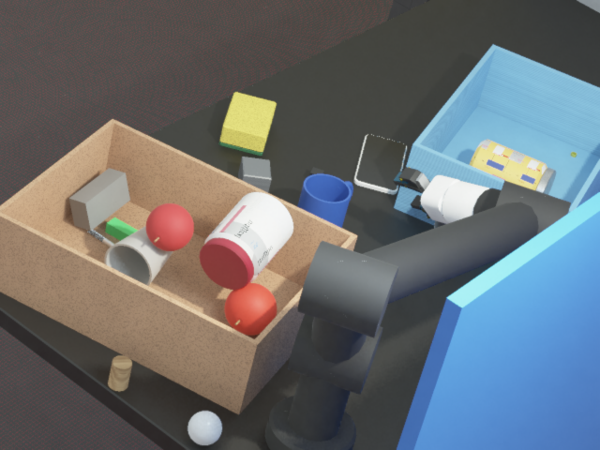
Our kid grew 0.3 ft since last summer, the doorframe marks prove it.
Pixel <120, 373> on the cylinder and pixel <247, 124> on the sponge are 2.1 ft apart.
